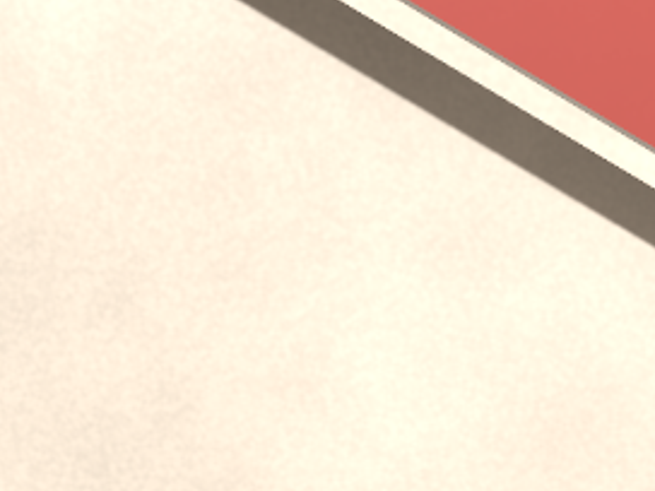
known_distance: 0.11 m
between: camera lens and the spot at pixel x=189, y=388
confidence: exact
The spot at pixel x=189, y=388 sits 0.11 m from the camera.
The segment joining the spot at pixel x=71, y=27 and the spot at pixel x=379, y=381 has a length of 0.036 m.
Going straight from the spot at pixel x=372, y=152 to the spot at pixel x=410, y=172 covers 0.003 m.
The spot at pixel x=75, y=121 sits 0.108 m from the camera.
